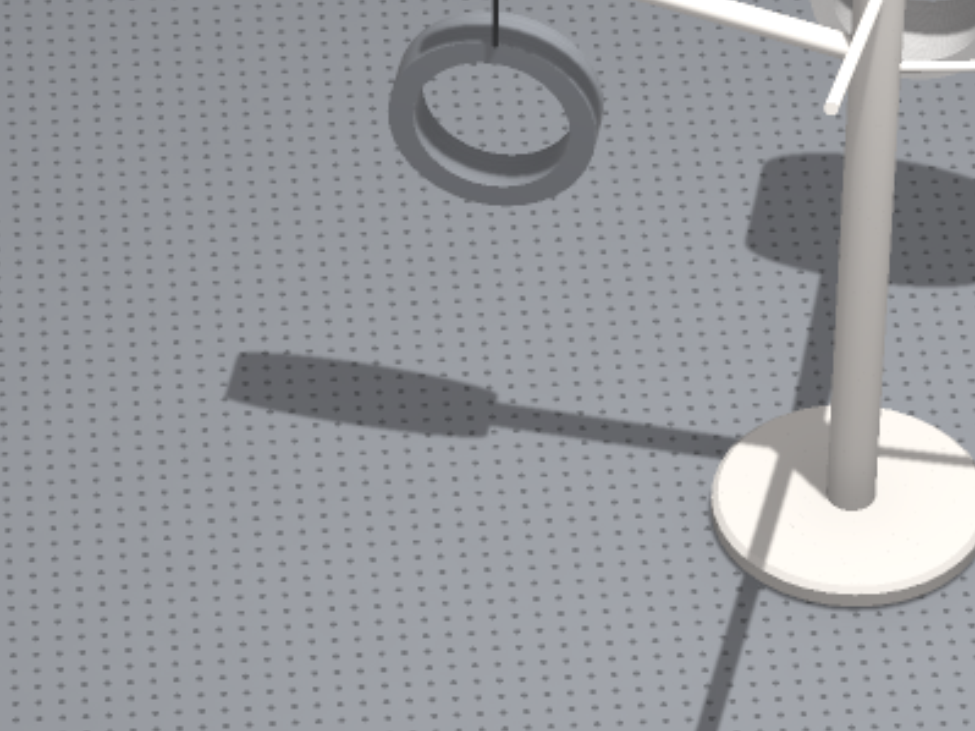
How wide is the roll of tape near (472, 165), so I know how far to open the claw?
0.3 ft
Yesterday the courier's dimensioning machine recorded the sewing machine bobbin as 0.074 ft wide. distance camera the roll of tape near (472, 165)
11.6 ft
